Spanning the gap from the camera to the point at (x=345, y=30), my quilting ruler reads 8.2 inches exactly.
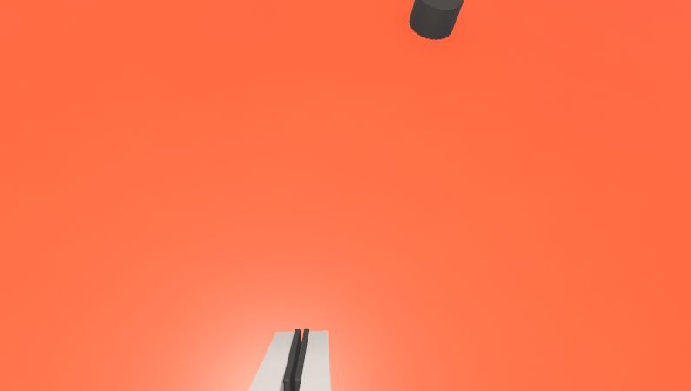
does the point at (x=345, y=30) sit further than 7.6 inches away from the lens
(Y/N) Y
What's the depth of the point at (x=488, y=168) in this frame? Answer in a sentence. It's 6.8 inches away.
